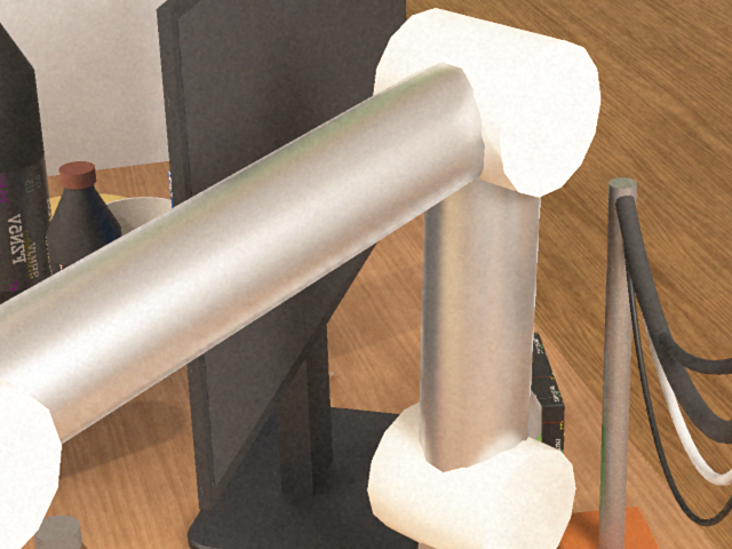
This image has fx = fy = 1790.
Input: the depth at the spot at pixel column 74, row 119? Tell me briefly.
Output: Along the camera's viewing axis, the spot at pixel column 74, row 119 is 1974 mm out.
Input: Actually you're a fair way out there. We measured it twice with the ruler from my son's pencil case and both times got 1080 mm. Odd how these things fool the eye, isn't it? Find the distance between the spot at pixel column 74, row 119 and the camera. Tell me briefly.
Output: The camera sees the spot at pixel column 74, row 119 at a depth of 1080 mm.
